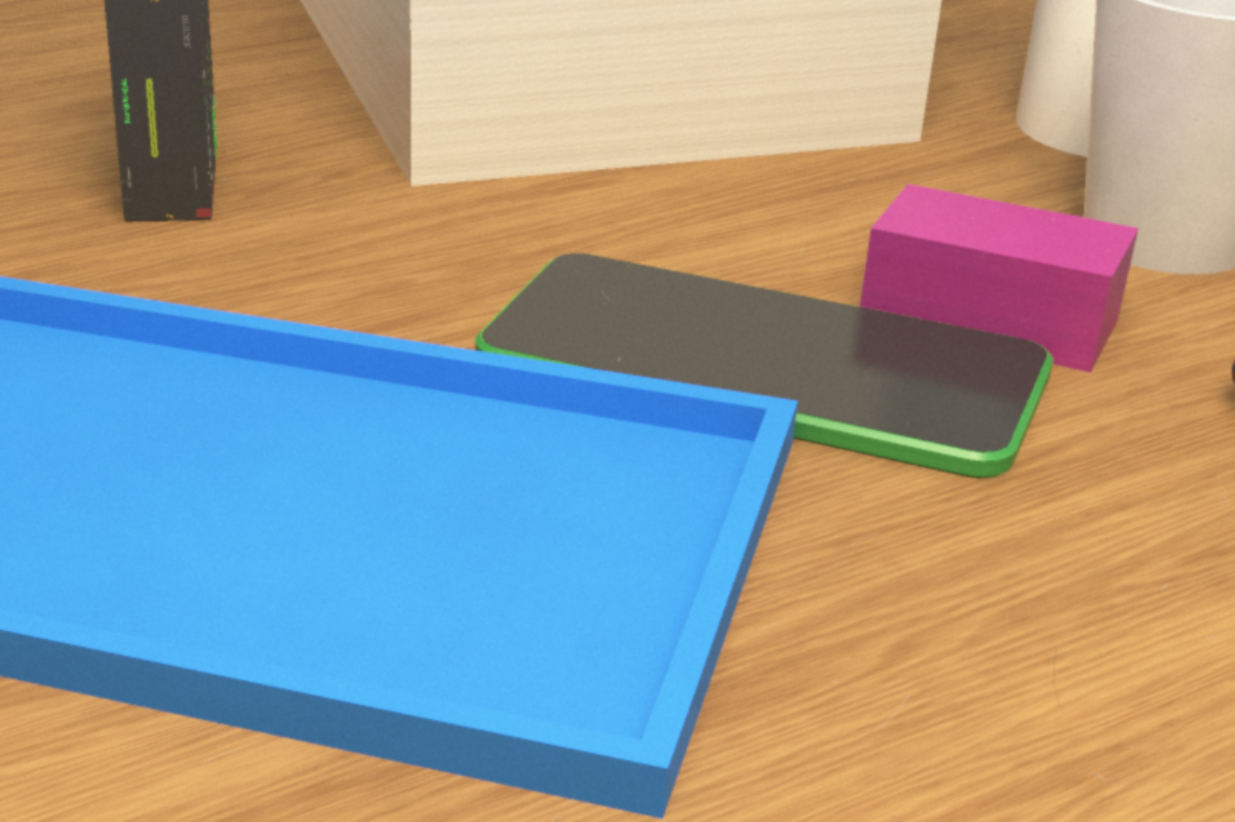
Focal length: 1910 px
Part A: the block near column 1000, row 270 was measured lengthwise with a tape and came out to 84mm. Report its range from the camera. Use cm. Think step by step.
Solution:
True span = 8.4 cm, as given
Edge pixels: (868, 245), (1121, 301)
Span in pixels = sqrt((1121 - 868)^2 + (301 - 245)^2) = 259 px
Depth = focal length * true span / span in pixels = 1910 * 8.4 / 259 = 61.9 cm
